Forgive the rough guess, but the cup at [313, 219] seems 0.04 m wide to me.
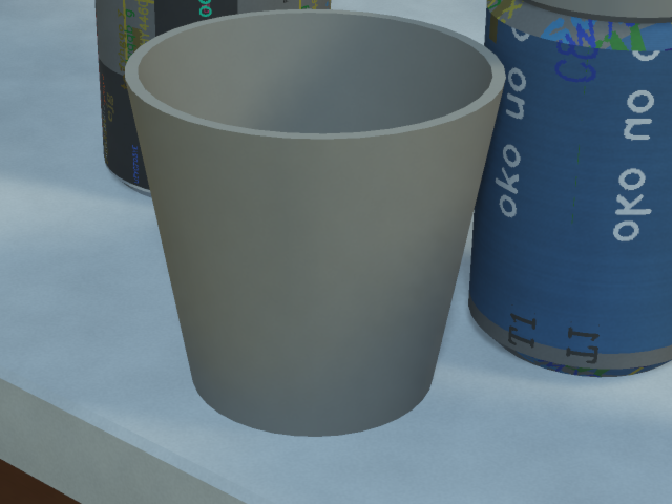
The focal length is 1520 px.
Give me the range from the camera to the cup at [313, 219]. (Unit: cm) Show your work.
Real span ≈ 7.5 cm
Edges: (148, 179), (462, 255)
Span in the image = √((462 - 148)² + (255 - 179)²) = 323 px
Depth = focal length · real span / span in the image = 1520 · 7.5 / 323 = 35.3 cm
